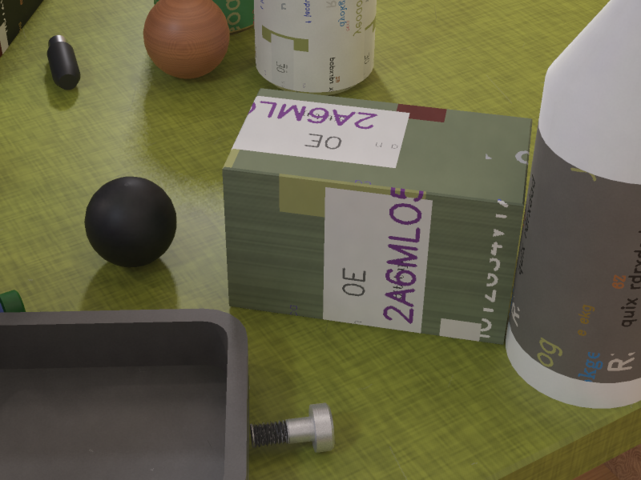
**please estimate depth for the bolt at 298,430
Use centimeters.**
44.8 cm

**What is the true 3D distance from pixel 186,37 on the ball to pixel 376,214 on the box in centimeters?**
22.7 cm

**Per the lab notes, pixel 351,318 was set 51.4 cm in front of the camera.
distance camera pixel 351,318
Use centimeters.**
51.4 cm

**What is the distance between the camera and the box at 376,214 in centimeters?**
47.6 cm

